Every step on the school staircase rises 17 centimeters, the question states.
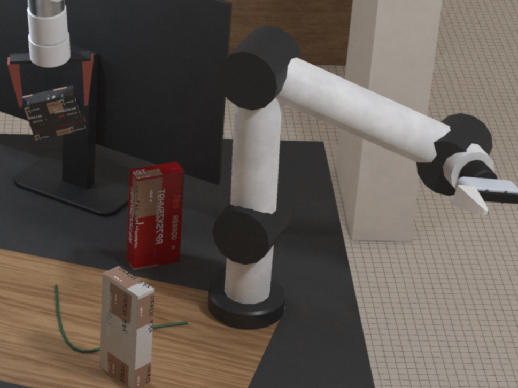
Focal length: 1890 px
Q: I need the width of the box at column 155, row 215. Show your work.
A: Distance from the camera: about 324.7 cm
Endpoints: (128, 215), (182, 217)
Span in pixels = sqrt((182 - 128)^2 + (217 - 215)^2) = 54 px
Real span = distance from the camera * span in pixels / focal length = 324.7 * 54 / 1890 = 9.3 cm
